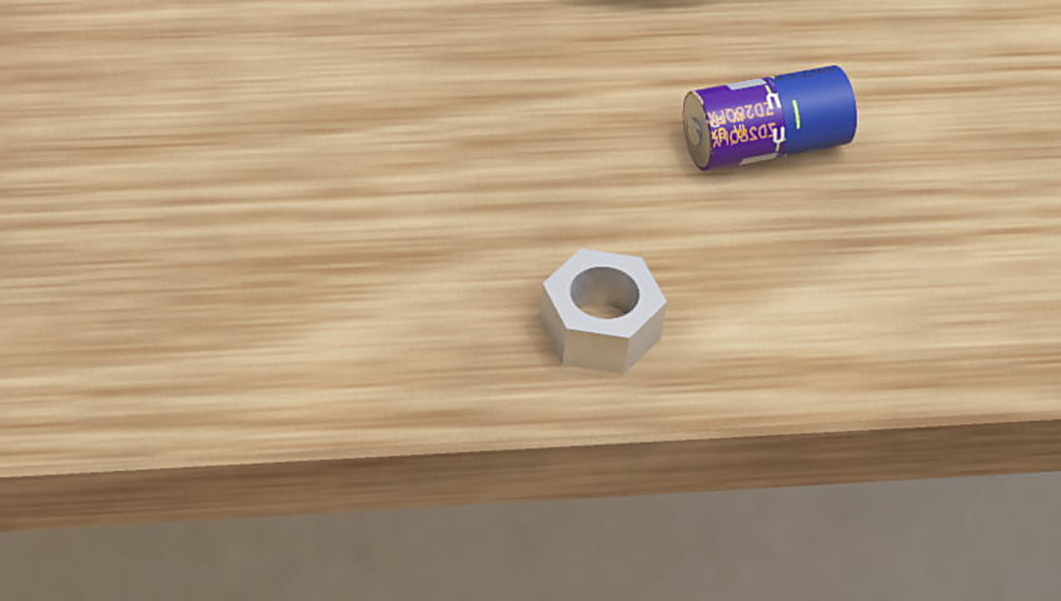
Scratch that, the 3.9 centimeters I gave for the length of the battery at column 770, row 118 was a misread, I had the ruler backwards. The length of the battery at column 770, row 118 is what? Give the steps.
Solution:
Depth ≈ 76.3 cm
Endpoints: (684, 133), (855, 102)
Size in the image = √((855 − 684)² + (133 − 102)²) = 174 px
Focal length ≈ 2400 px
Real size = depth × size in the image / focal length = 76.3 × 174 / 2400 = 5.5 cm
